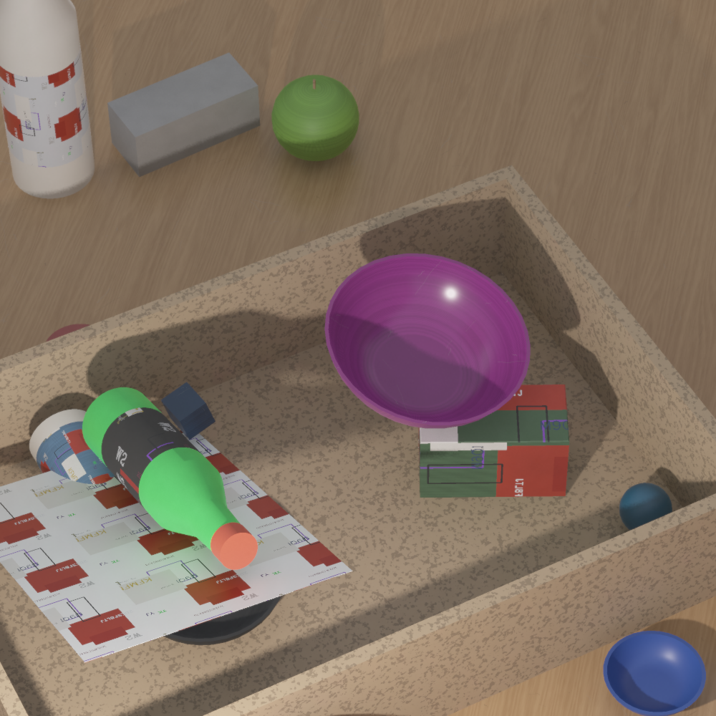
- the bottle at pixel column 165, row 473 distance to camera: 7 feet.
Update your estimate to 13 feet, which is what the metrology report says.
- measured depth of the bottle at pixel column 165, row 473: 13 feet.
